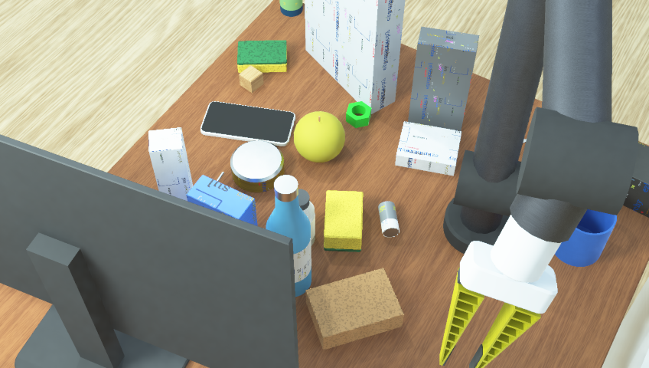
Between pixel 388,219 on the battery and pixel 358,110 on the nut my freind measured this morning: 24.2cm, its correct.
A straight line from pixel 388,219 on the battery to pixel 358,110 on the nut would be 24.2cm long.
